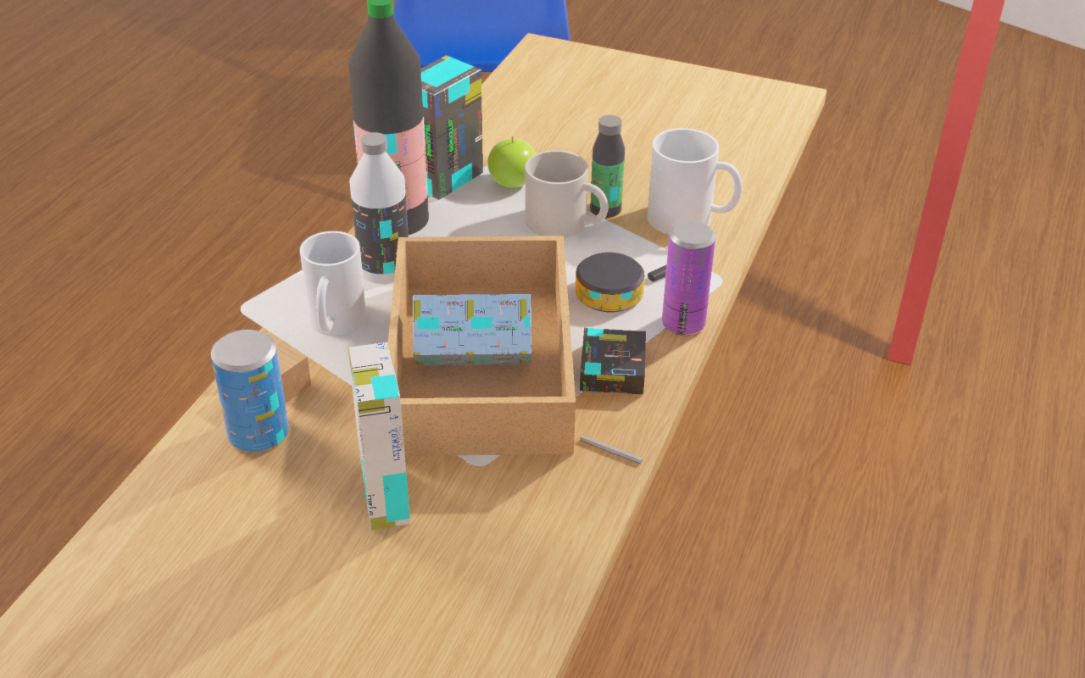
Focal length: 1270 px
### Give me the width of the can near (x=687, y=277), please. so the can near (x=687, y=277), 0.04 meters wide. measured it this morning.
0.04 meters

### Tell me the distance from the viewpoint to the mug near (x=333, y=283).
approximately 1.11 meters

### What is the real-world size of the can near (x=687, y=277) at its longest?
approximately 0.11 meters

